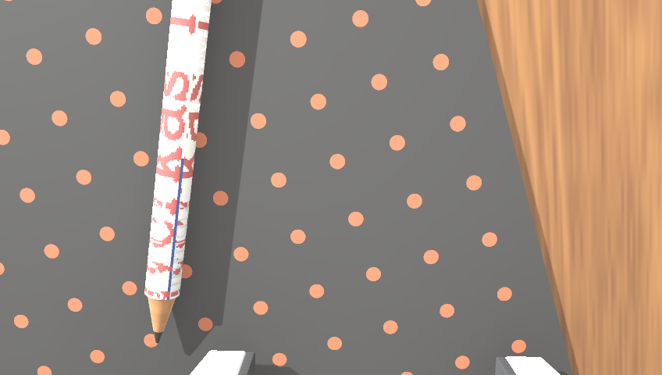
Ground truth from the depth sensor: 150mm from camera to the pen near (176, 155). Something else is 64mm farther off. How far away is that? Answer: That would be 214mm.
